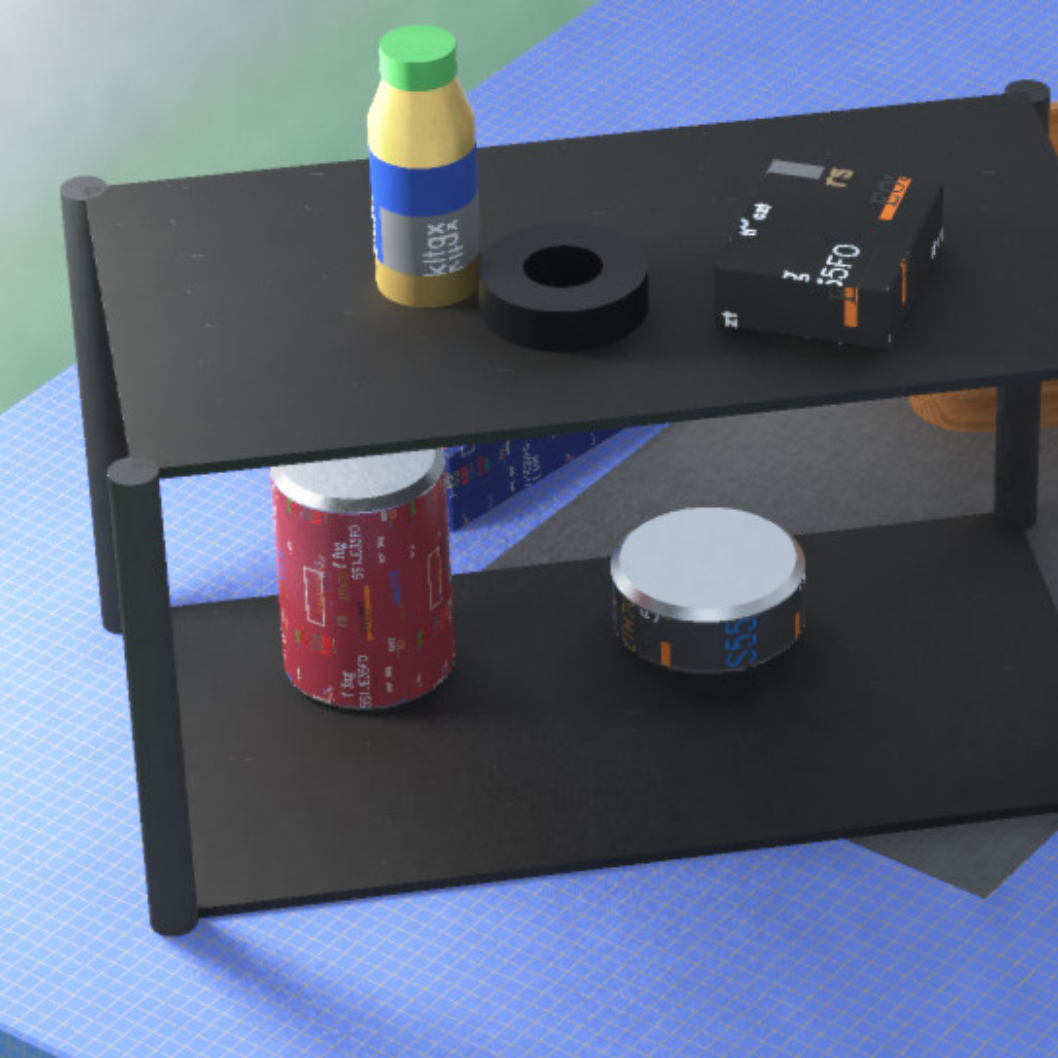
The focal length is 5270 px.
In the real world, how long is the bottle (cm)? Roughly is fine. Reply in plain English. It's 11 centimeters long.
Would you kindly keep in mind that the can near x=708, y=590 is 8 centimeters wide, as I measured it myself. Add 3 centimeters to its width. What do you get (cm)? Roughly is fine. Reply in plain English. Going by the figure you gave, it's 11 centimeters.
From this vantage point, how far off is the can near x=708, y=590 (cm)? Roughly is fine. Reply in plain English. It's 218 centimeters away.
